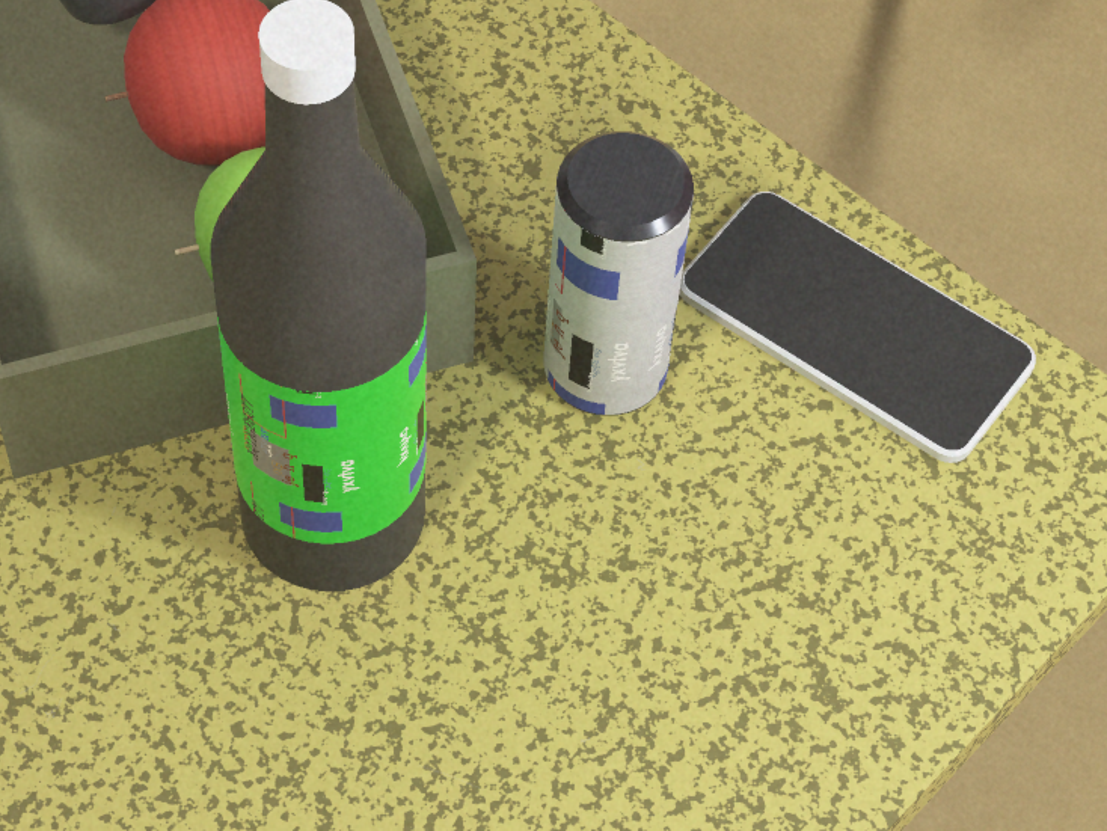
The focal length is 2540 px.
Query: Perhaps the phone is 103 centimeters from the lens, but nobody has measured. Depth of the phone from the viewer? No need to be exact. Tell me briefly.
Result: Looks like 109 centimeters.
